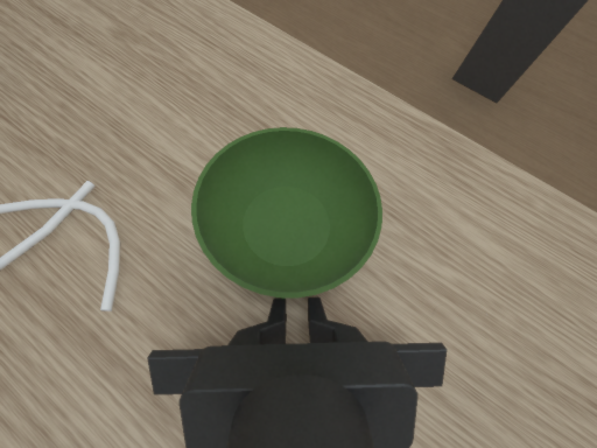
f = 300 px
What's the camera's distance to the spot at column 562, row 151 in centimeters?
115.4 centimetres
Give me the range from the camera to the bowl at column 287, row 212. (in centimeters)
21.9 centimetres
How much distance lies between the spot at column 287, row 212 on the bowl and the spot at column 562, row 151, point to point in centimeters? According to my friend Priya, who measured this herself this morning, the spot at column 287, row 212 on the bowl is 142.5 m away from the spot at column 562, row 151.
It looks closer to 142.5 centimetres, so I'd double-check that 142.5 m.
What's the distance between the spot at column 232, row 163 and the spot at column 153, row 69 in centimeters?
14.9 centimetres
